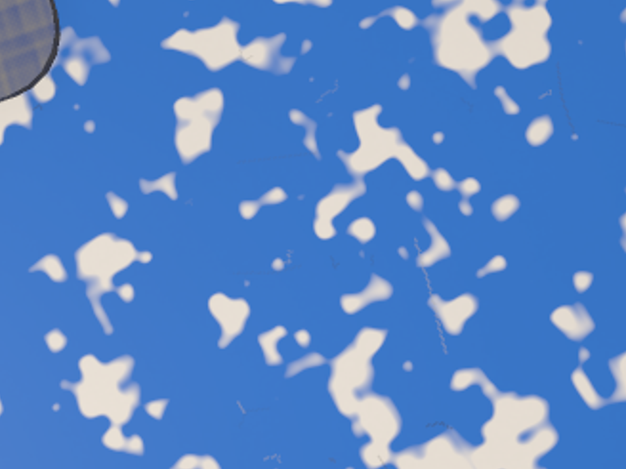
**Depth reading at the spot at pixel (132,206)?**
157 millimetres

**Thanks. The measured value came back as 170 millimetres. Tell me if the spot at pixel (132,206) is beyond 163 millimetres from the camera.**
yes

